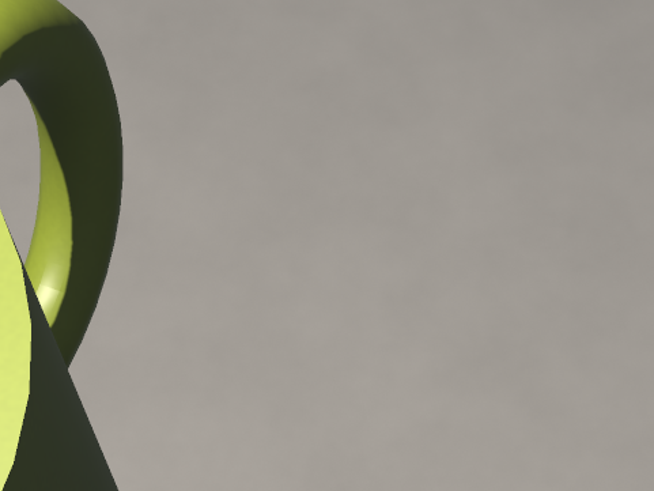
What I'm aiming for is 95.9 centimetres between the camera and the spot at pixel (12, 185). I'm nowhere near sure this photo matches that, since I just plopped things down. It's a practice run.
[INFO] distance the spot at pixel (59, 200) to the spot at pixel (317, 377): 120.5 centimetres.
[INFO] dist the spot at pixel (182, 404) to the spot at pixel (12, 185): 19.6 centimetres.
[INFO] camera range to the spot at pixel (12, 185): 153.7 centimetres.
